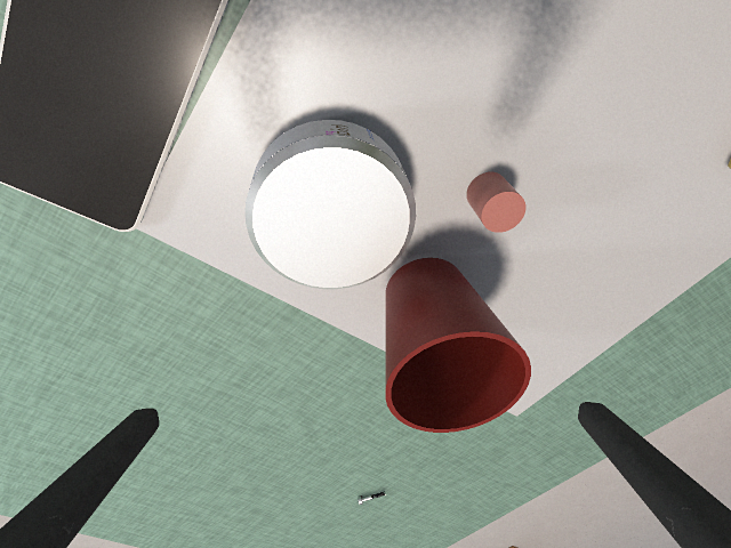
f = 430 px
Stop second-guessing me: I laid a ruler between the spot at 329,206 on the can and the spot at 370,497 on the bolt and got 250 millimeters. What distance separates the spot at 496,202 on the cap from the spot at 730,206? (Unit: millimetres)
129
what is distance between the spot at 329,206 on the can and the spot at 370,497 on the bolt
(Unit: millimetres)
250
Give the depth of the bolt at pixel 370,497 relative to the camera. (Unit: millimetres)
318
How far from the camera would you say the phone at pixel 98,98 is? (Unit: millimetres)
147
